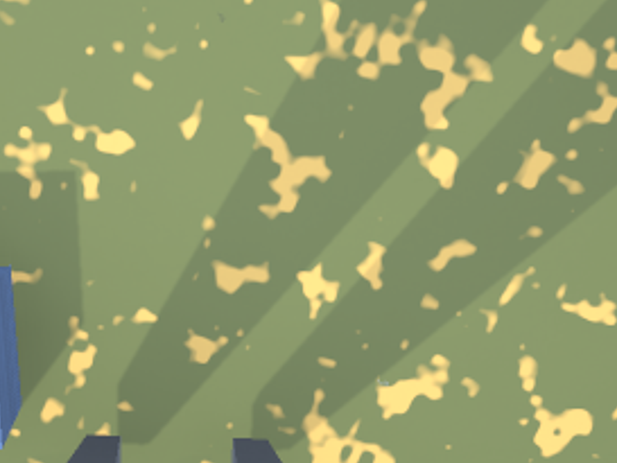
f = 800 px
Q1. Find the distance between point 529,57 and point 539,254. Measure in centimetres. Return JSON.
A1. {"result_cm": 2.9}

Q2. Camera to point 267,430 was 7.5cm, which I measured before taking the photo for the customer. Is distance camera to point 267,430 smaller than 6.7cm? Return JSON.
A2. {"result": false}

